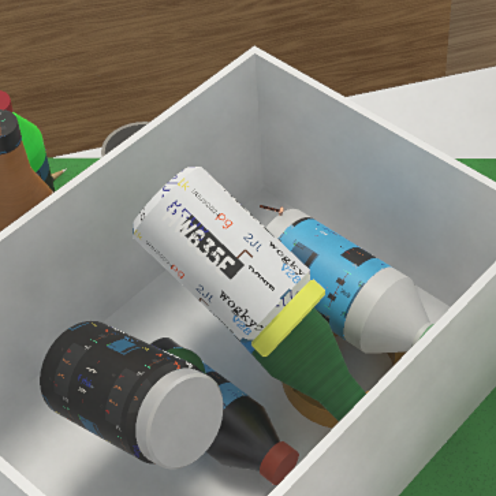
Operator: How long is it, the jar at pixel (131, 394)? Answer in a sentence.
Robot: The overall length of the jar at pixel (131, 394) works out to 5.4 in.
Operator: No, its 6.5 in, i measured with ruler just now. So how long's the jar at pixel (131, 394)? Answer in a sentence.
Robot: The overall length of the jar at pixel (131, 394) works out to 6.5 in.
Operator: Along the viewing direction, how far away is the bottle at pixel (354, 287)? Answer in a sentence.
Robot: The camera is separated from the bottle at pixel (354, 287) by 45.7 in.
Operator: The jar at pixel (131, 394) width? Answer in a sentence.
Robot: Width-wise, the jar at pixel (131, 394) comes in at 3.3 in.
